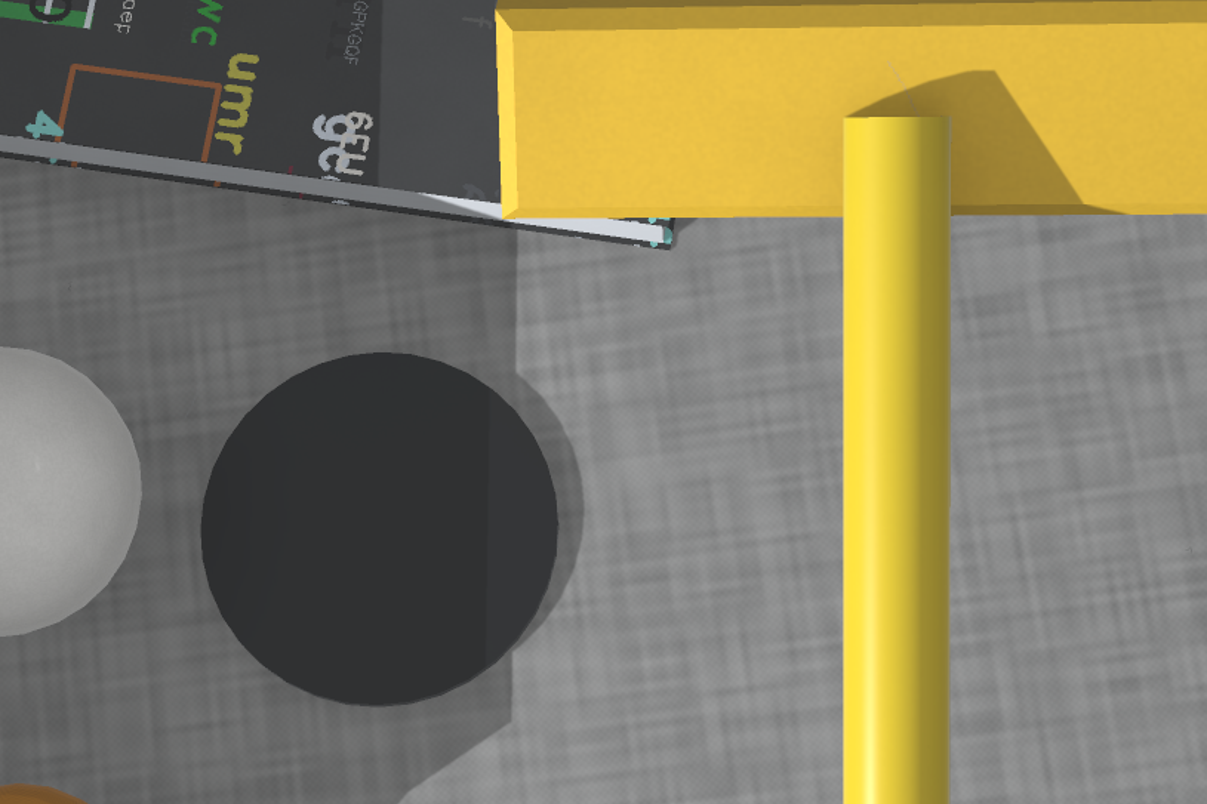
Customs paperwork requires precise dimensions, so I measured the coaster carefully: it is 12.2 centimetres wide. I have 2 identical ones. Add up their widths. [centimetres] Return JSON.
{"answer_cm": 24.4}

